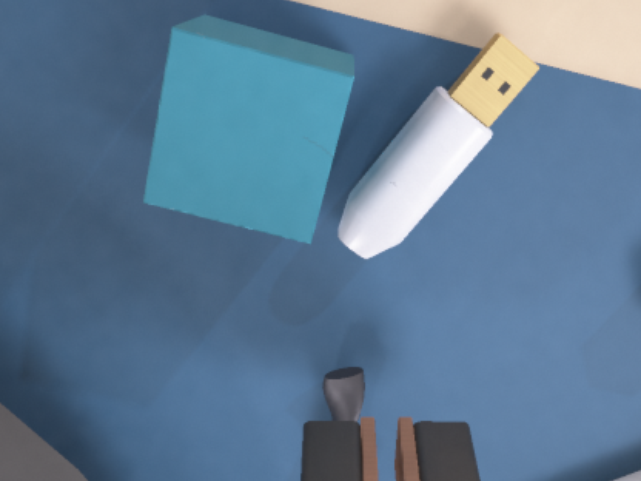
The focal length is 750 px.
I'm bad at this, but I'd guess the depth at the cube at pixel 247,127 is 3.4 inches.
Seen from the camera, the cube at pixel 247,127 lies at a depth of 4.2 inches.
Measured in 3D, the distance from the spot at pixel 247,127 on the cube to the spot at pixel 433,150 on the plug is 1.2 inches.
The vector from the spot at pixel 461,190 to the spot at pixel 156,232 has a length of 2.2 inches.
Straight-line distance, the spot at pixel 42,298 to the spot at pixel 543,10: 4.1 inches.
